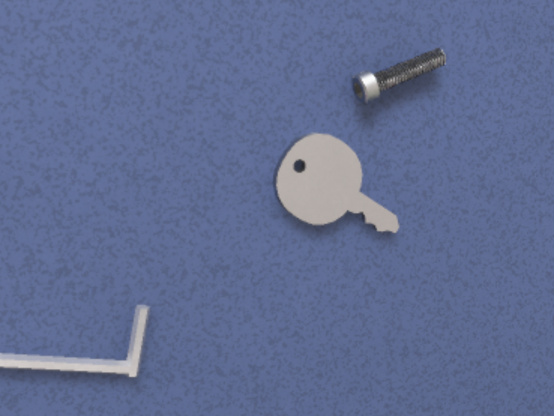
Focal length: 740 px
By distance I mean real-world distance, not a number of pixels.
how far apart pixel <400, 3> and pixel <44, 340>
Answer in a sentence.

The distance is about 144 millimeters.

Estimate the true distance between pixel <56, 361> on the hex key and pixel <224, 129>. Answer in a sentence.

I'd say 80 millimeters.

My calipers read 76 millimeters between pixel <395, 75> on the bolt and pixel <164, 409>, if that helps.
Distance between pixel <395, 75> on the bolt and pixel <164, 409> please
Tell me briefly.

76 millimeters, as you mentioned.

